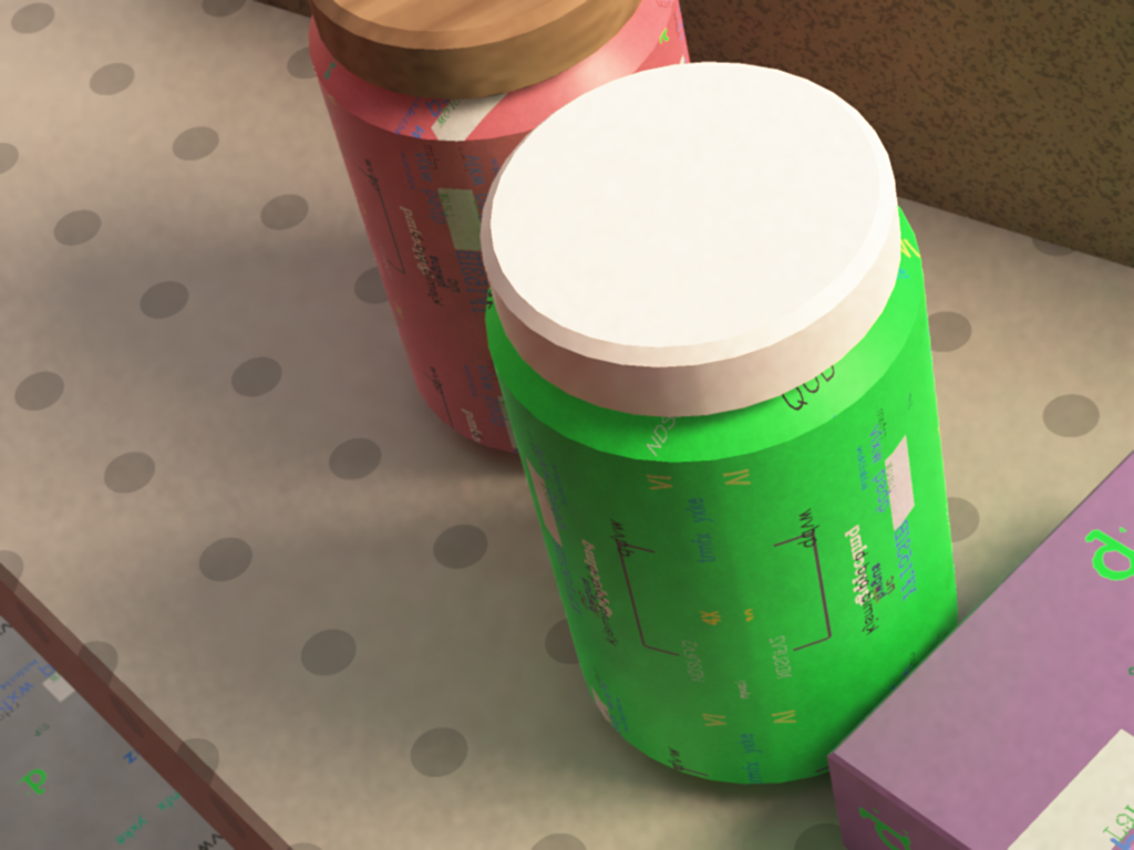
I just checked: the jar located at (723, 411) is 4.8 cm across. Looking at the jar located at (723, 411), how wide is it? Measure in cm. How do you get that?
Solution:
Real size ≈ 4.8 cm (as stated)
No estimate is needed, so the answer is 4.8 cm.
